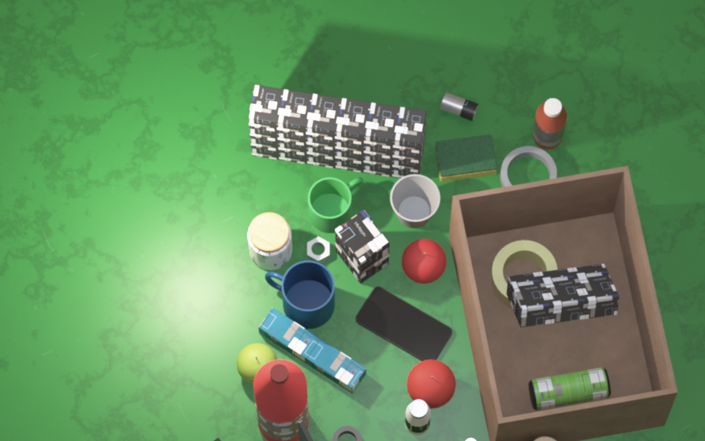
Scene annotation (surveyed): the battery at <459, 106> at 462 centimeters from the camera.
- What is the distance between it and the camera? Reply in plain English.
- The camera sees the battery at <459, 106> at a depth of 462 centimeters.
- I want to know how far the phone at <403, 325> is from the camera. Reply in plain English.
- The range from the camera to the phone at <403, 325> is 453 centimeters.
